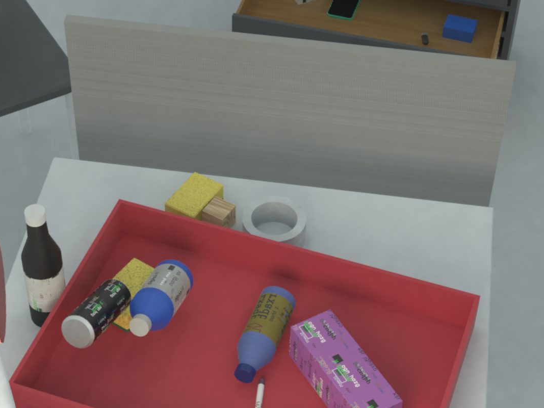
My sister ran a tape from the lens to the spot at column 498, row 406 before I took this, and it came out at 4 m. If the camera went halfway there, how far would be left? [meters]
2 m
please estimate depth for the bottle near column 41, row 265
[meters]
2.7 m
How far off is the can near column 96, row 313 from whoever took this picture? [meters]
2.65 m
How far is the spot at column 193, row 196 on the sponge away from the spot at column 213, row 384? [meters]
0.5 m
